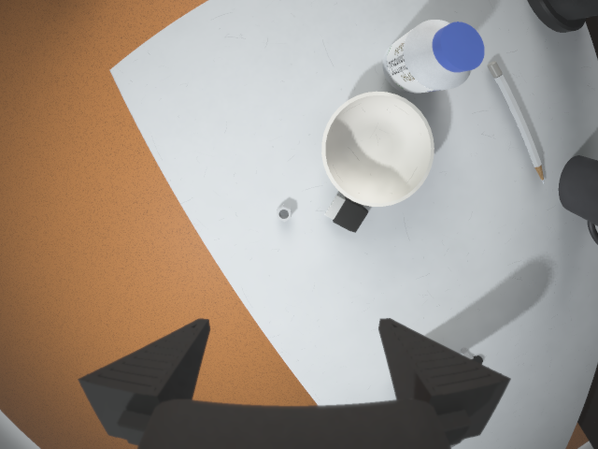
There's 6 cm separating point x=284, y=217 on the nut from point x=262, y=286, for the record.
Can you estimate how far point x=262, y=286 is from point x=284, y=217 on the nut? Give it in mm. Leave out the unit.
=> 60
